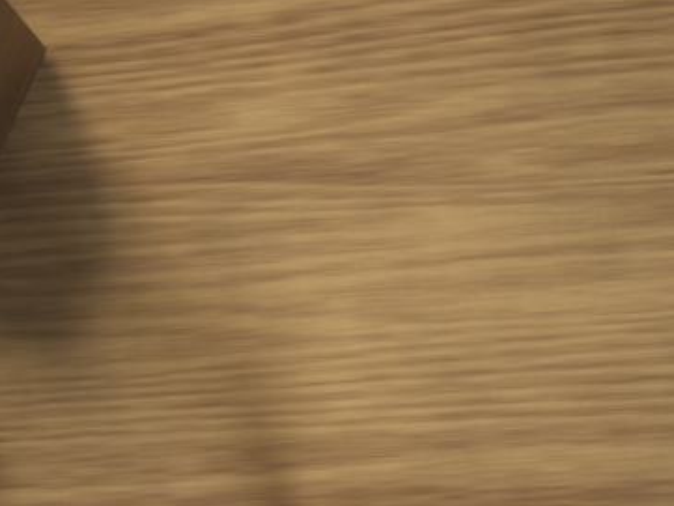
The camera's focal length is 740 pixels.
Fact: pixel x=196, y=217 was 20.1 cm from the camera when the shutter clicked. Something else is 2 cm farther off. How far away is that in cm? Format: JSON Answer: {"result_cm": 22.1}
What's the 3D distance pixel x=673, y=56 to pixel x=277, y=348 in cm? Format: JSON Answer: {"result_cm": 13.2}
